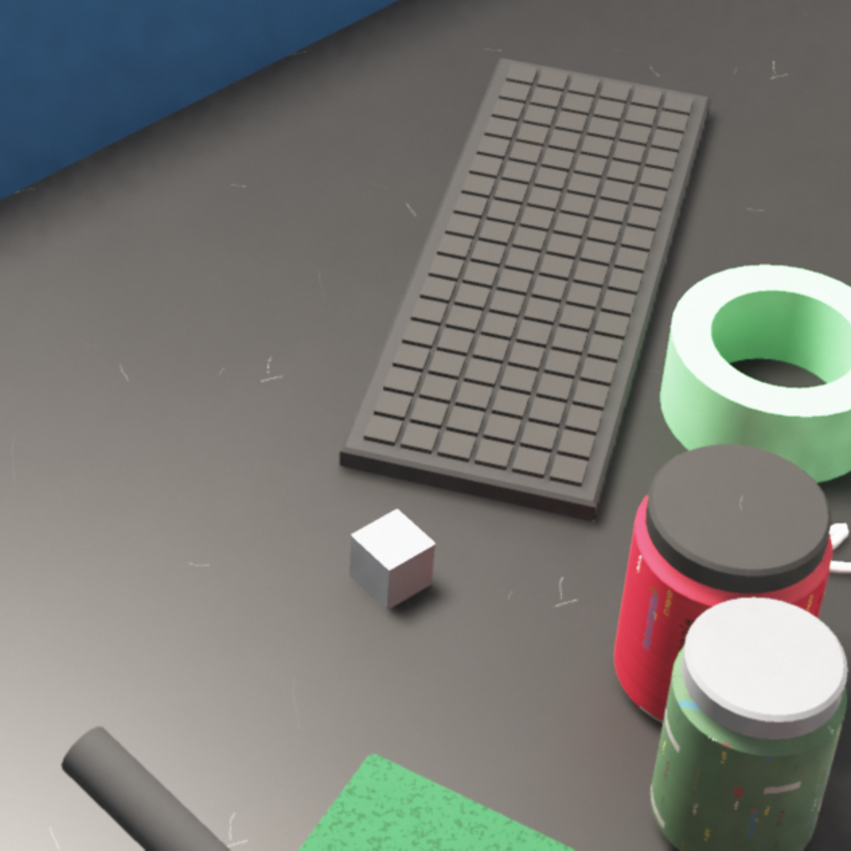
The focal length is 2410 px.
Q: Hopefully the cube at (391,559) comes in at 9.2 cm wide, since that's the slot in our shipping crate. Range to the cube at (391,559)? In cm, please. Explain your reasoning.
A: Actual size ≈ 4.0 cm
Endpoints: (355, 580), (427, 538)
Apparent size = √((427 − 355)² + (580 − 538)²) = 83 px
Depth = focal length × actual size / apparent size = 2410 × 4.0 / 83 = 116.1 cm
